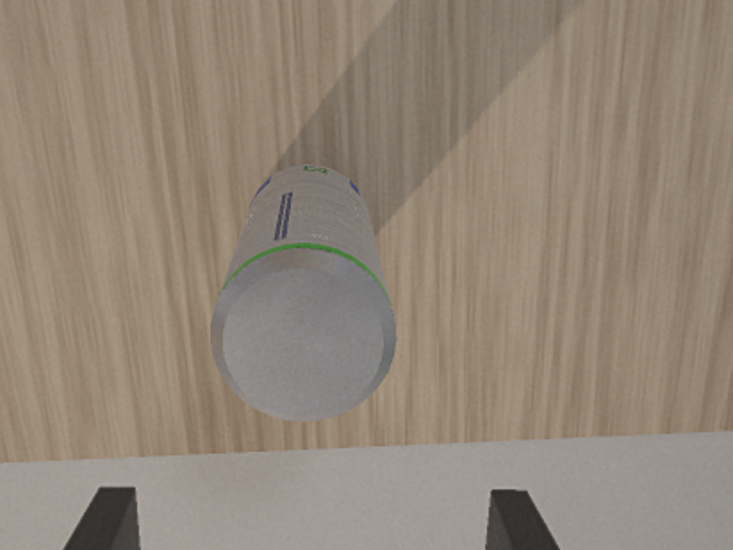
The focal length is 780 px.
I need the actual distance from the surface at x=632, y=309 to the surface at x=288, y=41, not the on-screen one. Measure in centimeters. Around 19.4 cm.
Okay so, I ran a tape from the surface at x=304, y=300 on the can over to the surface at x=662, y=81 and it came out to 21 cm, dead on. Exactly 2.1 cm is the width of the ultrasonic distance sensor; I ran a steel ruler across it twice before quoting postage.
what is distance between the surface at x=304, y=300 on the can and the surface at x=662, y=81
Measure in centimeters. Straight line: 21 cm.
